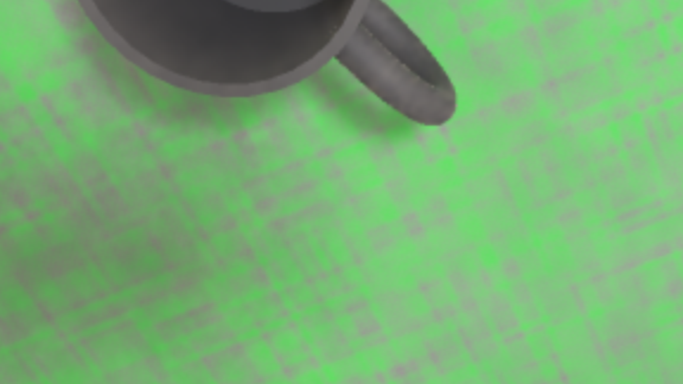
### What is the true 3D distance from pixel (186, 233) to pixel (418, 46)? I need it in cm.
10.6cm

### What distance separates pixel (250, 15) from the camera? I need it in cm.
27.9cm

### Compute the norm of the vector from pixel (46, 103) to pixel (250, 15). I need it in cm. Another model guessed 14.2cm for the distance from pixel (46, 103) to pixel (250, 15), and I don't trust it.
7.3cm

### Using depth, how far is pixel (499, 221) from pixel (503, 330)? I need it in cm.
4.3cm

